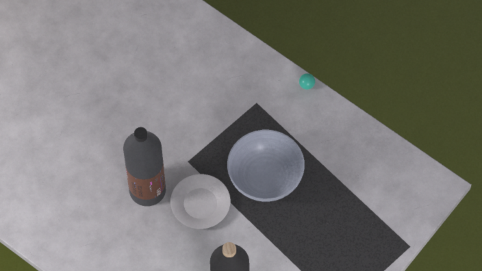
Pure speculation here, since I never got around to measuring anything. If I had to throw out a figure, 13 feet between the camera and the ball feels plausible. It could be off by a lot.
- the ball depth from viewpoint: 15.4 feet
